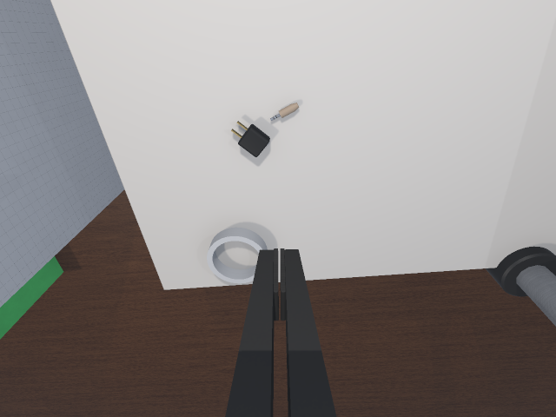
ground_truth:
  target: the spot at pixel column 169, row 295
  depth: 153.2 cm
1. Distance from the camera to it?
153.2 cm
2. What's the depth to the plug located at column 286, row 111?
37.6 cm
